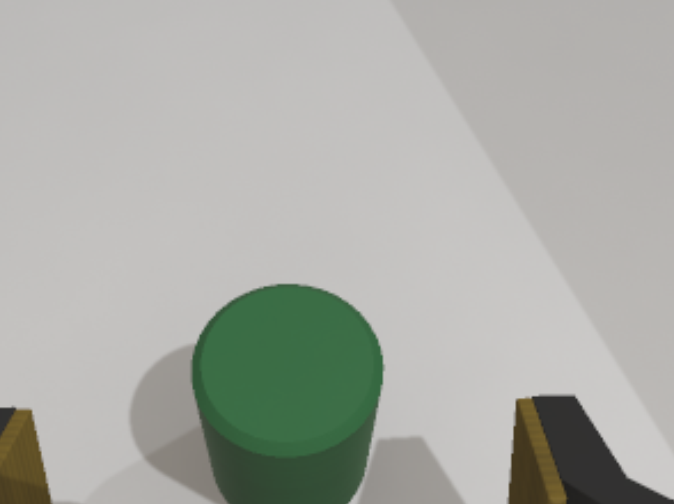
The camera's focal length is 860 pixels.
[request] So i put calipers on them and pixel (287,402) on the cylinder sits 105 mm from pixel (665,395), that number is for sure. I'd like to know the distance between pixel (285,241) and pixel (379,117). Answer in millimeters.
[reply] 52 mm
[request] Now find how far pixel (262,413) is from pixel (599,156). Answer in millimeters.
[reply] 144 mm
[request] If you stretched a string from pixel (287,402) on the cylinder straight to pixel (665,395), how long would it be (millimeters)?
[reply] 105 mm
